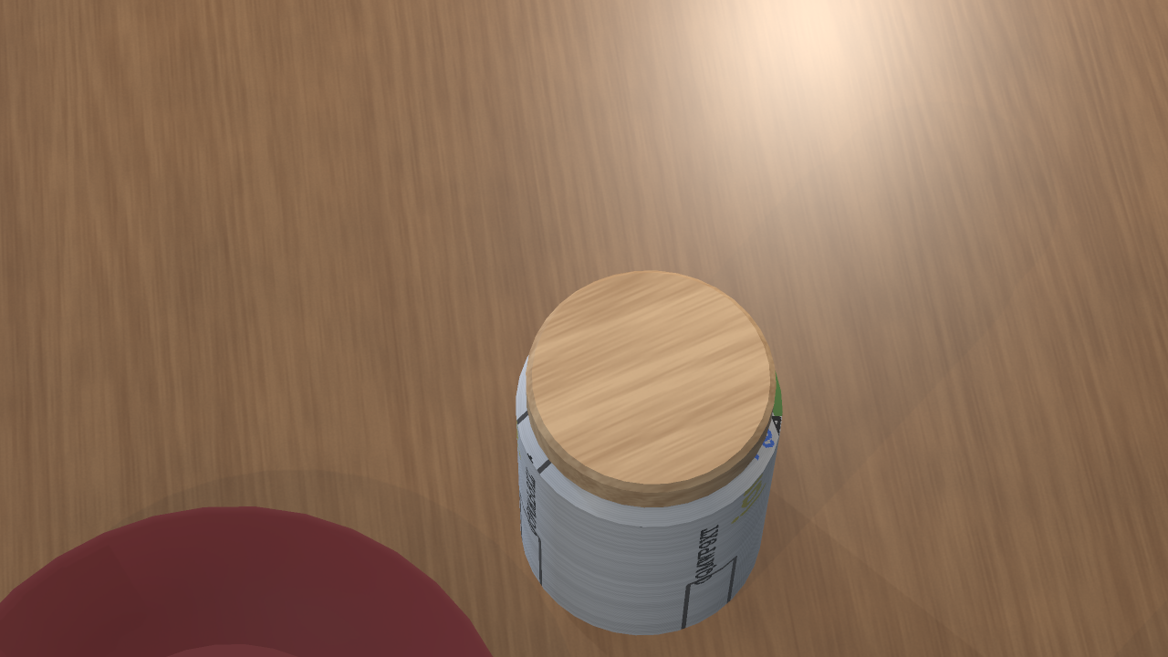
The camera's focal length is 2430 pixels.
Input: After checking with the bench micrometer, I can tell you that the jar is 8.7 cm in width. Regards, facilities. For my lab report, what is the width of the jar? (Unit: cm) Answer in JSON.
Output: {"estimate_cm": 8.7}
